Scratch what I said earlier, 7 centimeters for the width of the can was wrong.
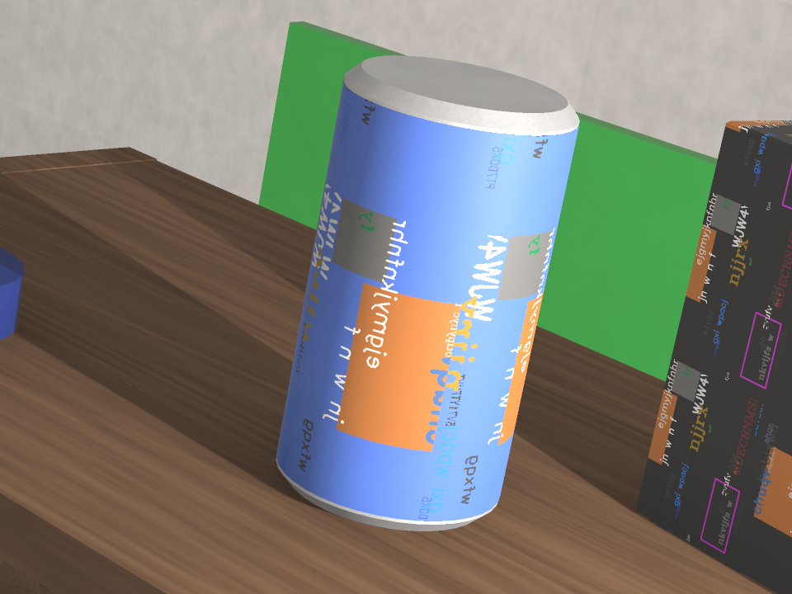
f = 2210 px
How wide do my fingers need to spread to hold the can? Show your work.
Distance: about 61.5 cm
Edge pixels: (308, 274), (538, 315)
Size in pixels = sqrt((538 - 308)^2 + (315 - 274)^2) = 234 px
Physical size = distance * size in pixels / focal length = 61.5 * 234 / 2210 = 6.5 cm
